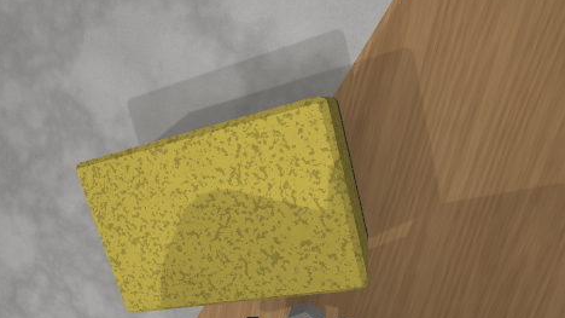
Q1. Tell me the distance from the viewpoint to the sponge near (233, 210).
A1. 109 millimeters

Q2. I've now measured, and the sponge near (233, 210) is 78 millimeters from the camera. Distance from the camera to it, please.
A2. 78 millimeters

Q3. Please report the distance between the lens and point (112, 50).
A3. 111 millimeters

